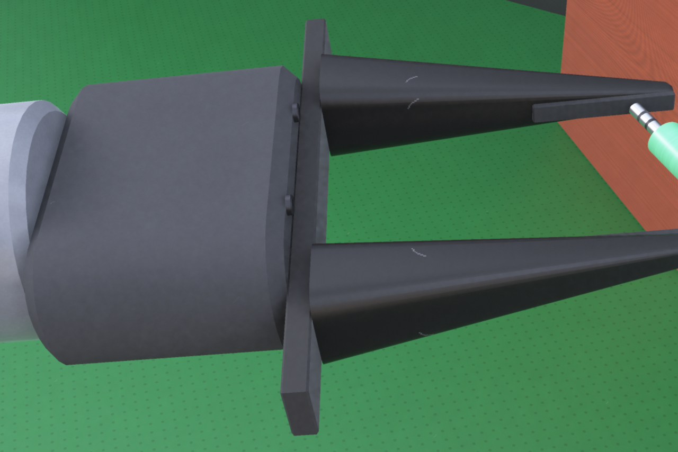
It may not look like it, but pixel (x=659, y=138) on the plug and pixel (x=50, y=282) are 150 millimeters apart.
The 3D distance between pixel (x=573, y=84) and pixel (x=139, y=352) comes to 130 millimeters.
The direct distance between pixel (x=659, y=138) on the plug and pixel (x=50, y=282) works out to 150 millimeters.
